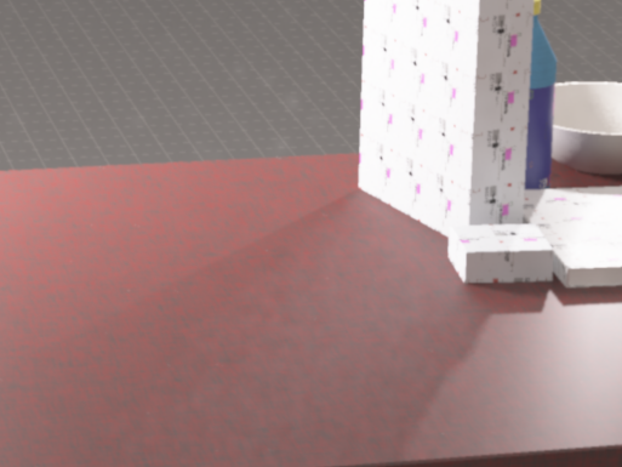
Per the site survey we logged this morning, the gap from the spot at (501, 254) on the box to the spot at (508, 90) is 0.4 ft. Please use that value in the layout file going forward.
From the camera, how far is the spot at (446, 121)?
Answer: About 6.8 ft
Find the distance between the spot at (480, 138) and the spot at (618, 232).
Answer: About 0.4 ft
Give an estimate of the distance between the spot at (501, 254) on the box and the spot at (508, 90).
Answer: 0.4 ft
